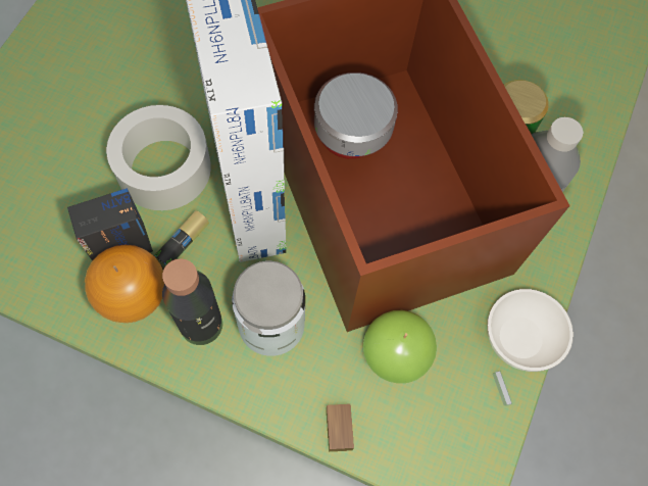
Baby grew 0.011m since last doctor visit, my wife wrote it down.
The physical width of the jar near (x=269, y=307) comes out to 0.067m.
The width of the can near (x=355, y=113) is 0.083m.
